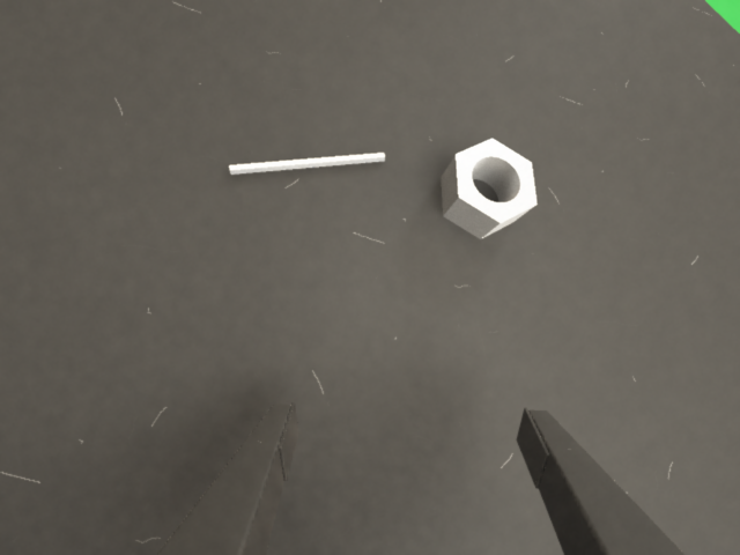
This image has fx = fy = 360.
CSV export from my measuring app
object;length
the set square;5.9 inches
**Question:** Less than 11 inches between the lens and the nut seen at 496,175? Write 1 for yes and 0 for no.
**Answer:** 1

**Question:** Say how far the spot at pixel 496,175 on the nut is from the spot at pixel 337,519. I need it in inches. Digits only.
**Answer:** 6.7

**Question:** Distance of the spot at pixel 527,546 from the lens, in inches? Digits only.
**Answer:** 5.7

